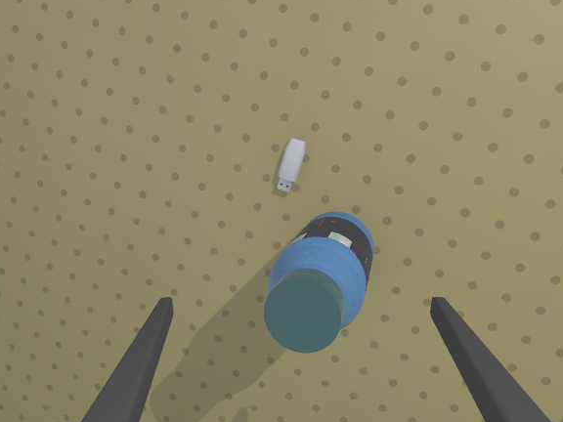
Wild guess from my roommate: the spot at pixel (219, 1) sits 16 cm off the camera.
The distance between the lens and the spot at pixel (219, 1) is 27 cm.
